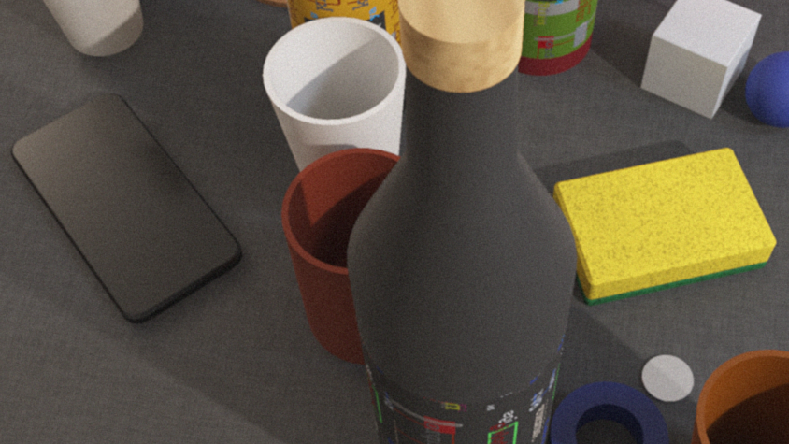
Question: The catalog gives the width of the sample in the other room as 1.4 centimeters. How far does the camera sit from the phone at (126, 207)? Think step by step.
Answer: Actual size ≈ 7.1 cm
Endpoints: (71, 242), (178, 167)
Apparent size = √((178 − 71)² + (242 − 167)²) = 131 px
Focal length ≈ 1040 px
Depth = focal length × actual size / apparent size = 1040 × 7.1 / 131 = 56.4 cm
